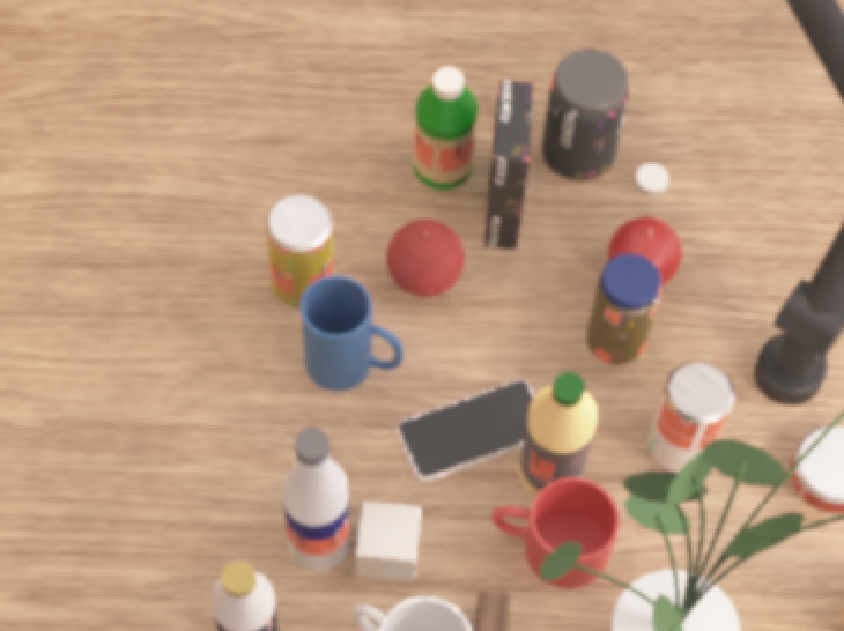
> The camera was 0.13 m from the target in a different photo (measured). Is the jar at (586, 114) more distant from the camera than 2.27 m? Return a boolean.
False
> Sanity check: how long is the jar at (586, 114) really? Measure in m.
0.14
